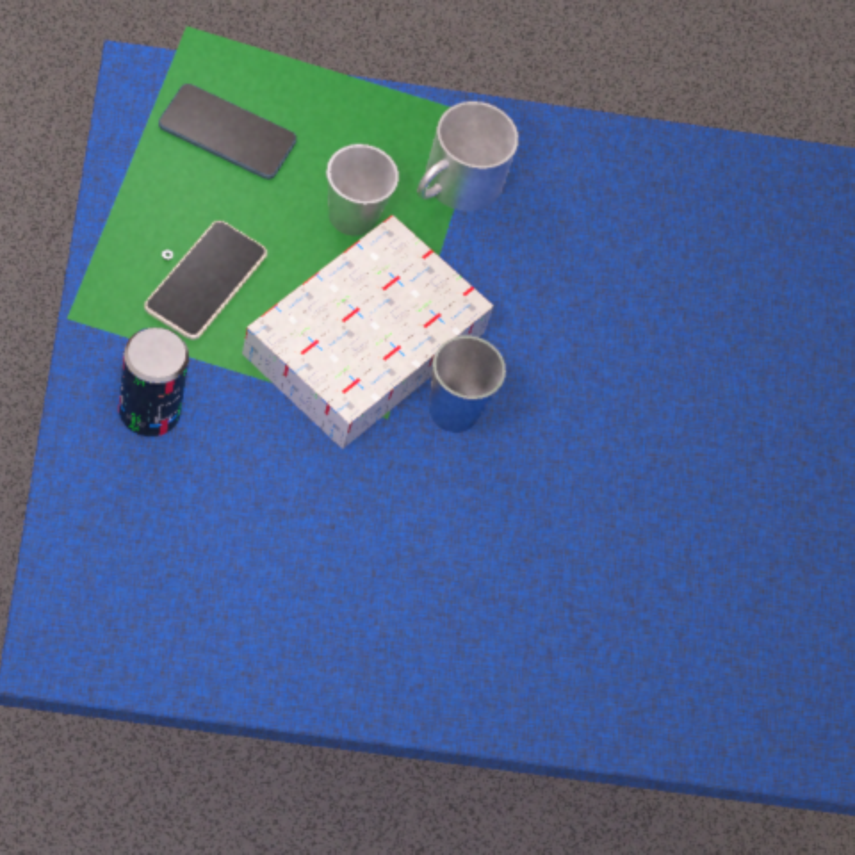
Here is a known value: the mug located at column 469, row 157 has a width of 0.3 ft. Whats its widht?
0.3 ft.

